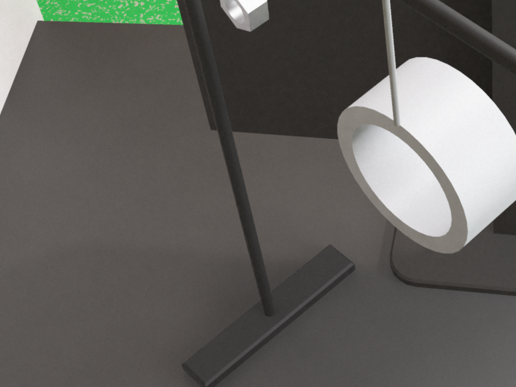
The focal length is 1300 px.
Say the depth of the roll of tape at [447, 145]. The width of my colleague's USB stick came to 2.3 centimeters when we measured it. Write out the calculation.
True size ≈ 9.6 cm
Endpoints: (374, 86), (492, 220)
Size in pixels = √((492 − 374)² + (220 − 86)²) = 179 px
Distance from the camera = focal length × true size / size in pixels = 1300 × 9.6 / 179 = 69.7 cm
